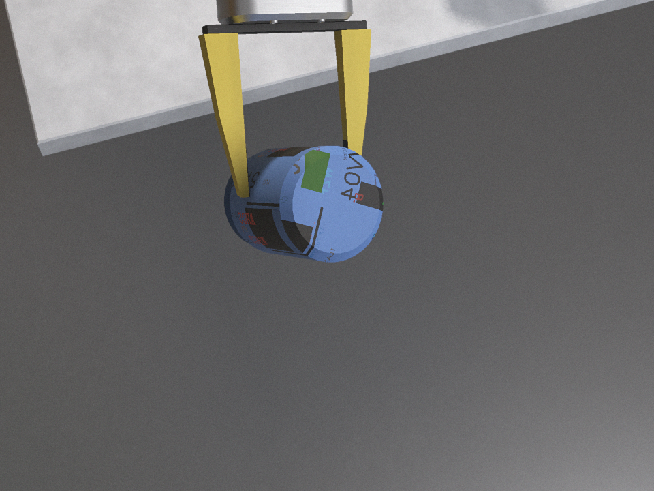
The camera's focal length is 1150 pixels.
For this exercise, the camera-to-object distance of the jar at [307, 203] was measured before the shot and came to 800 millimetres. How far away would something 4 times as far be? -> 3200 millimetres
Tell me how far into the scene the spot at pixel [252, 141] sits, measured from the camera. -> 2471 millimetres
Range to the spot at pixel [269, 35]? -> 1386 millimetres
